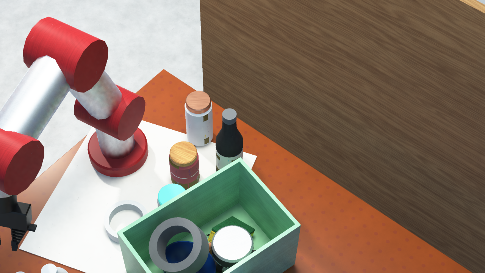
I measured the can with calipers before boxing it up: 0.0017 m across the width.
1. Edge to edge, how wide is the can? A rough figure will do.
About 0.1 m, going by the photo. Is 0.0017 m a typo?
